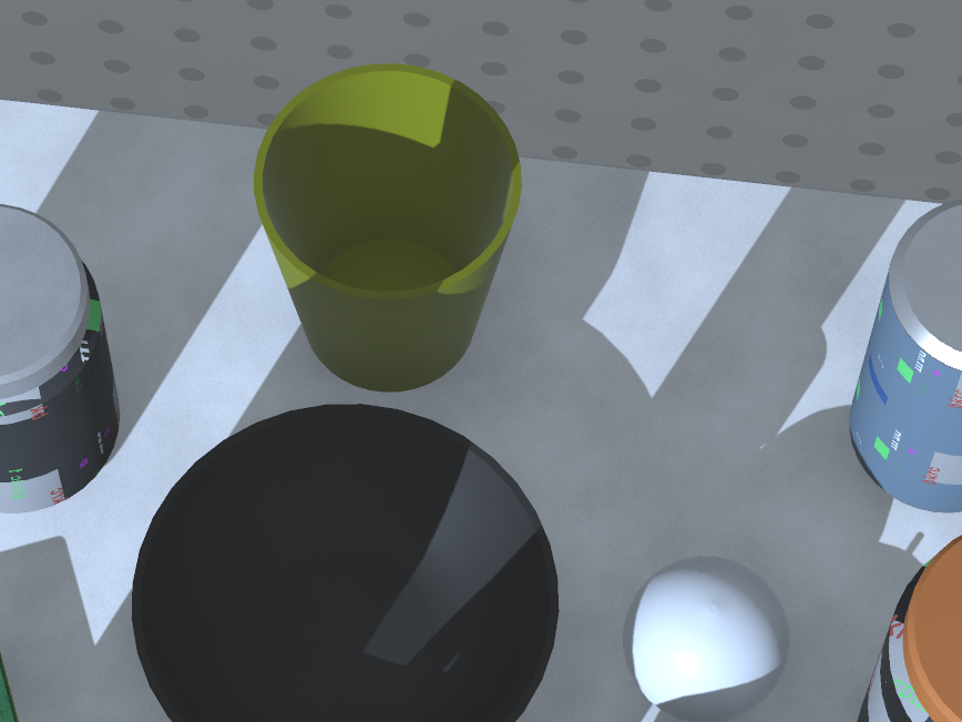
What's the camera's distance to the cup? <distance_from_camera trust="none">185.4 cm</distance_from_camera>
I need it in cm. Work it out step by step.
Physical span ≈ 8.7 cm
Edges: (254, 178), (497, 264)
Span in pixels = √((497 − 254)² + (264 − 178)²) = 258 px
Focal length ≈ 3380 px
Distance = focal length × physical span ÷ span in pixels = 3380 × 8.7 ÷ 258 = 114.0 cm
